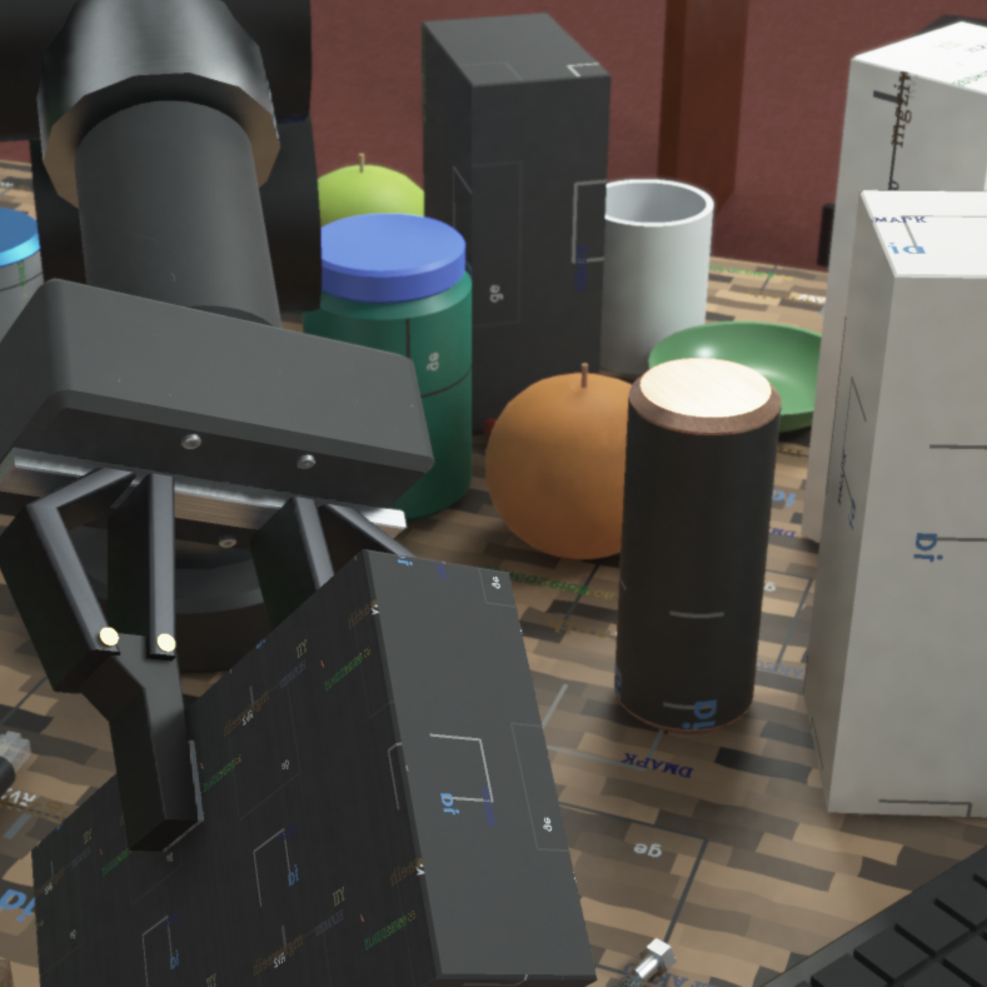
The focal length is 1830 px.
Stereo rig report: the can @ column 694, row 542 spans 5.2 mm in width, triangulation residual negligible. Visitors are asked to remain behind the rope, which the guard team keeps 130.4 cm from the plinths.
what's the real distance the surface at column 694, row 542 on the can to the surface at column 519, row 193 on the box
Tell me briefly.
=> Estimated: 25.4 cm.
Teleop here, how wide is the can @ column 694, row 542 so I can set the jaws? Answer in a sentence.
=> 5.2 mm can't be right. It looks like about 5.2 cm.
